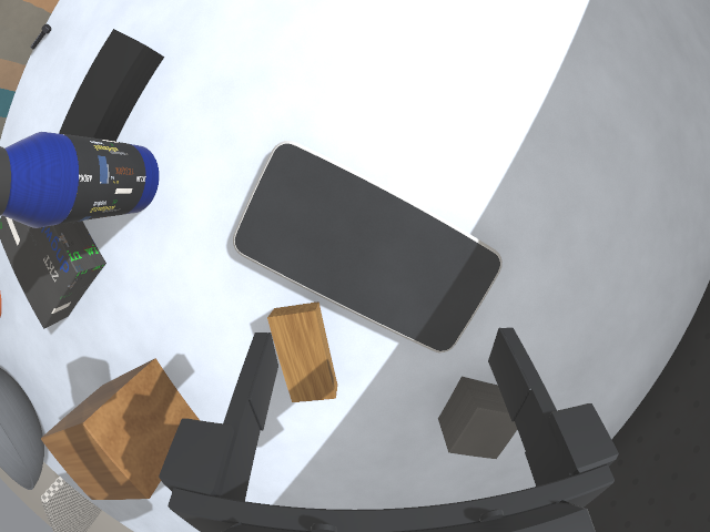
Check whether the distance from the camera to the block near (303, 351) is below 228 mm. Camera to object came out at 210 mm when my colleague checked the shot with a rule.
Yes.
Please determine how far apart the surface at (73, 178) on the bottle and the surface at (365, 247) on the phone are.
About 177 mm.
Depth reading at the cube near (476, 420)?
About 192 mm.
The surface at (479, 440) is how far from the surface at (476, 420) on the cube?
About 21 mm.
